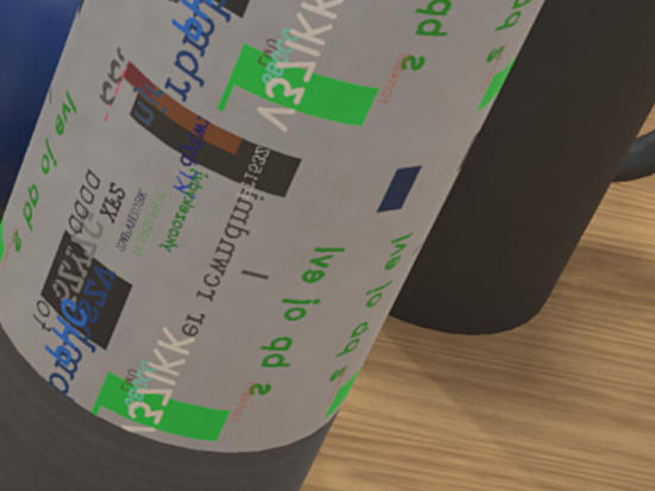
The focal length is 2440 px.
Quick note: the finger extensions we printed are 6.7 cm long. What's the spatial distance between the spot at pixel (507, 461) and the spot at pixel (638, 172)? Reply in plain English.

Roughly 9.6 cm.

